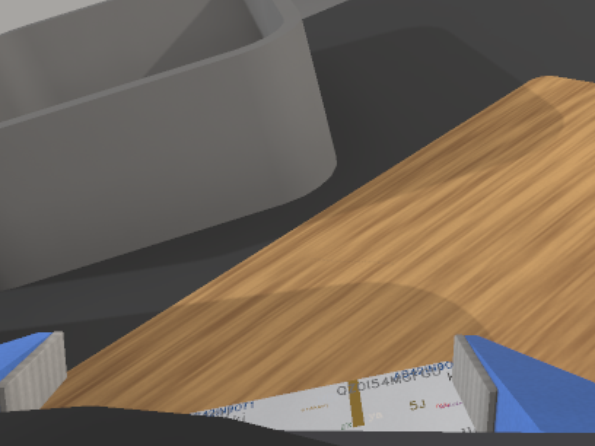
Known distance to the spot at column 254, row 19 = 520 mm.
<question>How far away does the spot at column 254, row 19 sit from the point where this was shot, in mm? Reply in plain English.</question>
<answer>The answer is 520 mm.</answer>
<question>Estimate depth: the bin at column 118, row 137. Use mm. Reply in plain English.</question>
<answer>That's 316 mm.</answer>
